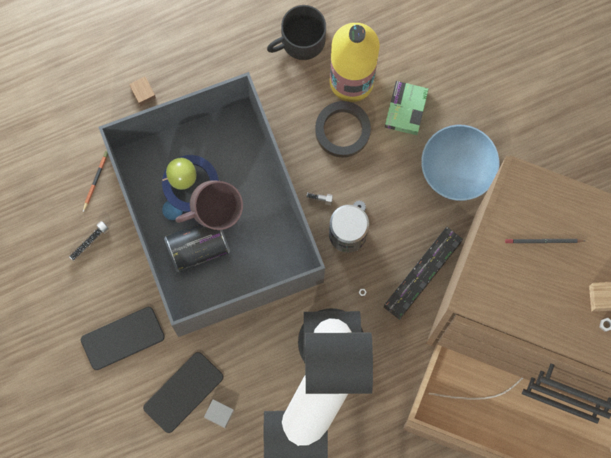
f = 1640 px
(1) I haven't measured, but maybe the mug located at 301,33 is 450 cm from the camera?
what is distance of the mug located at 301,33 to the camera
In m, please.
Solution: 3.26
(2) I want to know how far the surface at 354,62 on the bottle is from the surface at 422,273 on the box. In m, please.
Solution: 0.43
